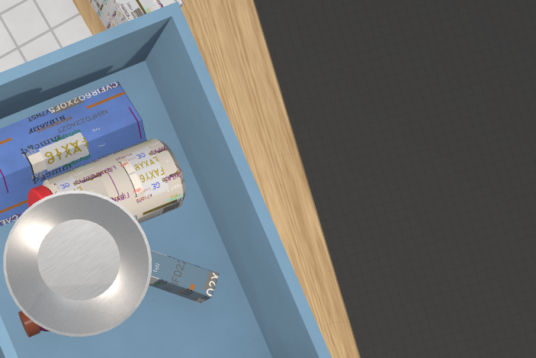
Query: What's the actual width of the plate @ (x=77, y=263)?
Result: around 0.15 meters
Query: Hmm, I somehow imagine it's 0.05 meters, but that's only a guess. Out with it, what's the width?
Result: around 0.15 meters
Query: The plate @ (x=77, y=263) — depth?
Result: around 2.04 meters
